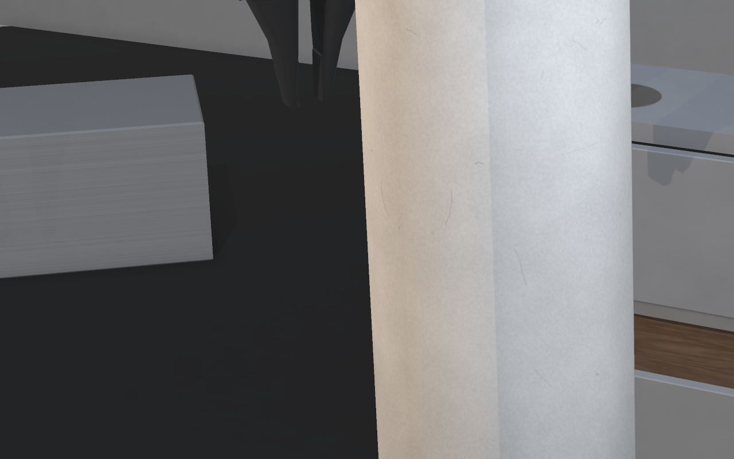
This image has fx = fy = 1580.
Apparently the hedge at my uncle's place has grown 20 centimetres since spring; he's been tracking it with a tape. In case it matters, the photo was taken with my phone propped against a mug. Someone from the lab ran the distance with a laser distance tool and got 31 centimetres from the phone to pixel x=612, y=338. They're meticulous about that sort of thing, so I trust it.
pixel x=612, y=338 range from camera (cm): 31
